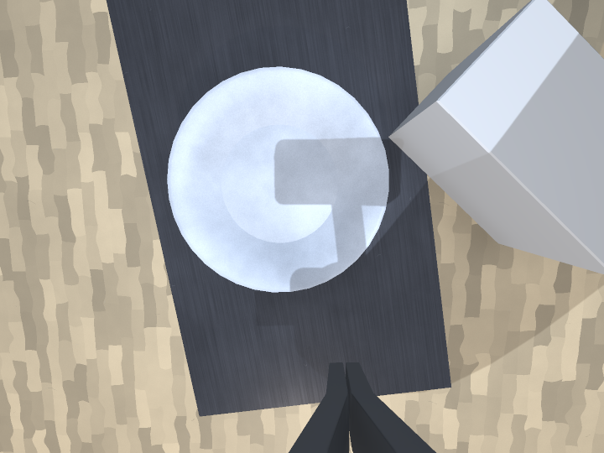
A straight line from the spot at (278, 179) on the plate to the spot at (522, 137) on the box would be 16cm long.
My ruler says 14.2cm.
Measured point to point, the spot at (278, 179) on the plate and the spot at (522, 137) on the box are 14.2cm apart.
